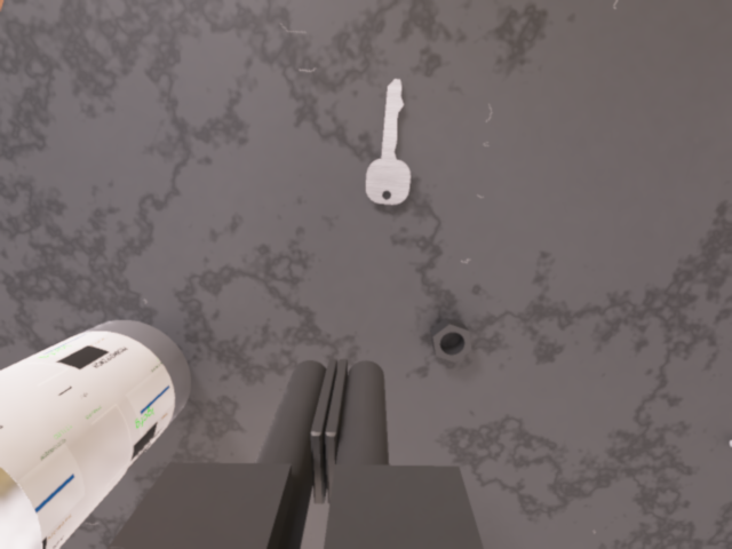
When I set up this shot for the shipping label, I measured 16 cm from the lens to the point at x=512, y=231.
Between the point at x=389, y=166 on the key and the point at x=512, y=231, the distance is 6.2 cm.
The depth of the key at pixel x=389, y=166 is 15.2 cm.
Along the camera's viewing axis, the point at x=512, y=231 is 16 cm out.
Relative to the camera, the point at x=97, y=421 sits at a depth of 12.2 cm.
